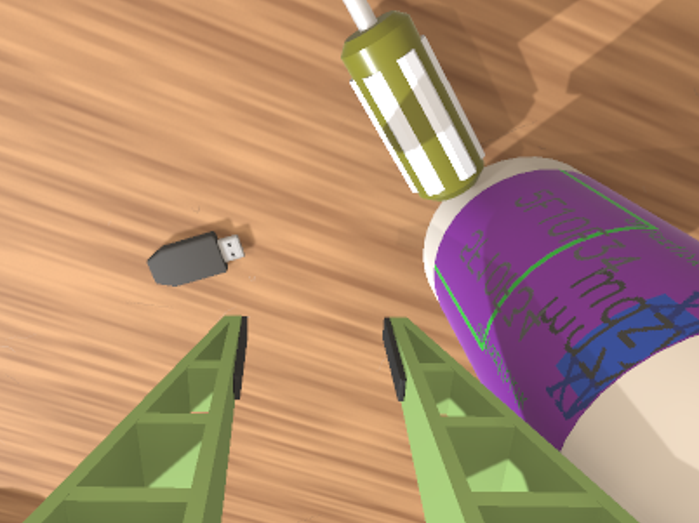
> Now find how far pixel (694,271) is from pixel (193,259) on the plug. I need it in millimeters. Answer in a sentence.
The distance is about 136 mm.
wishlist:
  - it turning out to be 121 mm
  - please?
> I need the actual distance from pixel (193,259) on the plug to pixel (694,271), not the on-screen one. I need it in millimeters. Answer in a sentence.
That's roughly 136 mm.
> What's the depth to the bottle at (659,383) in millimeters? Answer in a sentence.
It's 99 mm away.
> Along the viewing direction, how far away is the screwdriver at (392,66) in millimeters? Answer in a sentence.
It's about 159 mm away.
